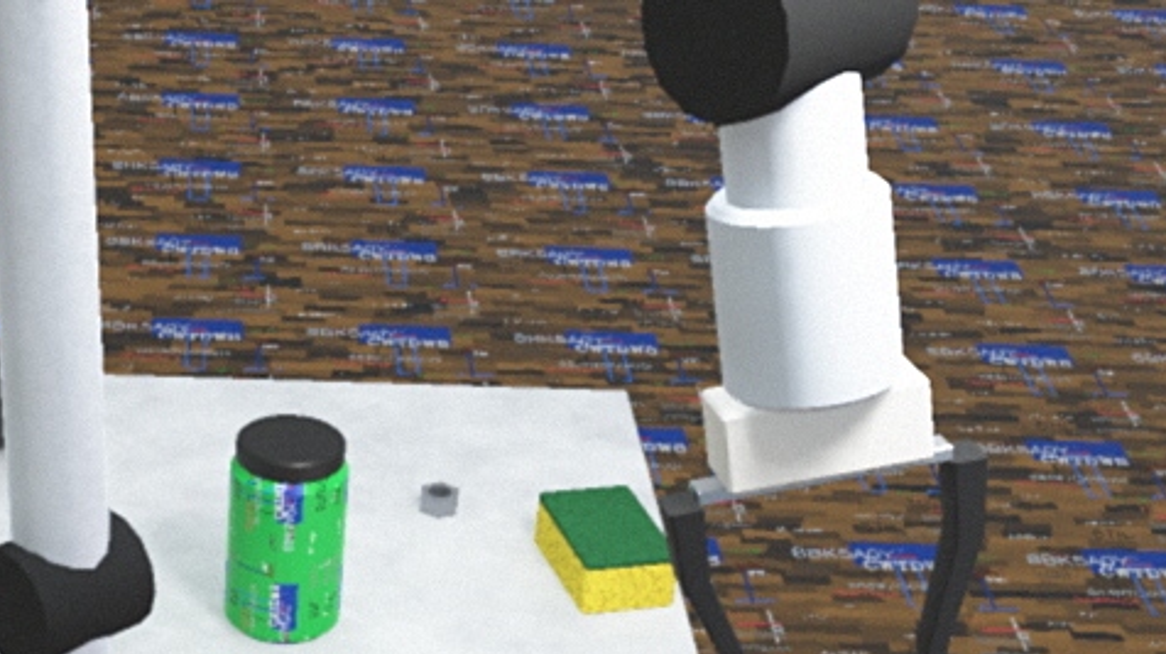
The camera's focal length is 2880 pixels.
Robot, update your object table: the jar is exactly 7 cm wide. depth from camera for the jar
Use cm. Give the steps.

Physical size ≈ 7.0 cm (from the question)
Opposite edges: (229, 525), (344, 532)
Size in pixels = √((344 - 229)² + (532 - 525)²) = 115 px
Depth = focal length · physical size / size in pixels = 2880 · 7.0 / 115 = 175.3 cm
